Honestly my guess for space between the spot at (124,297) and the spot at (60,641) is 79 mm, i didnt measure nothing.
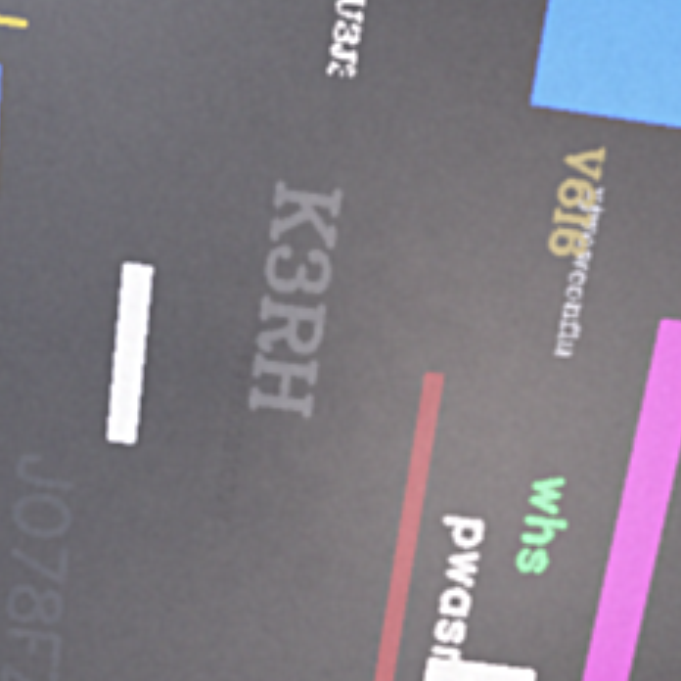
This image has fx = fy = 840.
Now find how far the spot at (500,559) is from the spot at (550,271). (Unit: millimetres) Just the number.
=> 64
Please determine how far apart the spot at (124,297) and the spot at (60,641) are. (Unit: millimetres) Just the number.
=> 80
